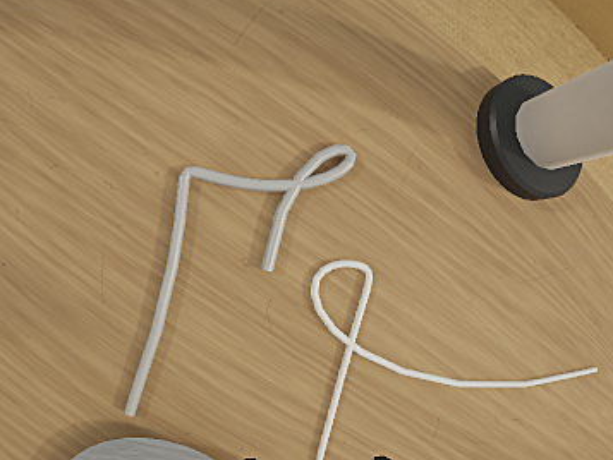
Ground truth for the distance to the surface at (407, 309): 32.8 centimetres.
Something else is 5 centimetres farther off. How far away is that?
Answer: 37.8 centimetres
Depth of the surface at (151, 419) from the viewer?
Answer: Approximately 28.8 centimetres
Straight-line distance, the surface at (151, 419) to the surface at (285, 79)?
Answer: Approximately 28.2 centimetres
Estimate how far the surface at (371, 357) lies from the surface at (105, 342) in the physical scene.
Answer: Approximately 20.3 centimetres
